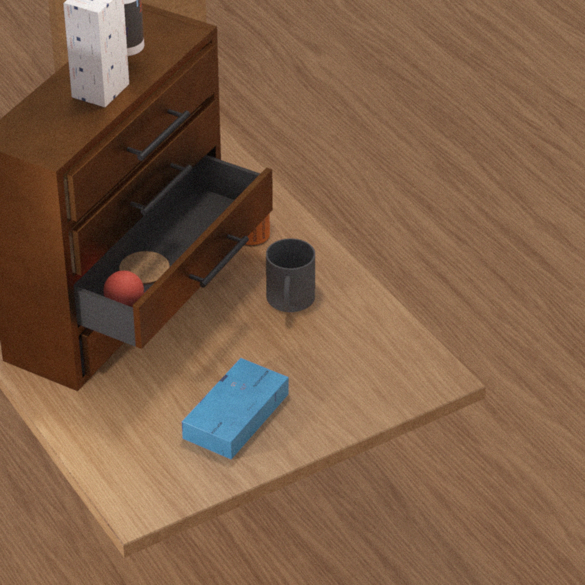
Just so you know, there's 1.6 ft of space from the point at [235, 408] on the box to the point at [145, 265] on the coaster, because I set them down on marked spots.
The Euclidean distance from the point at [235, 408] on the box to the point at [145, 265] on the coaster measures 1.6 ft.
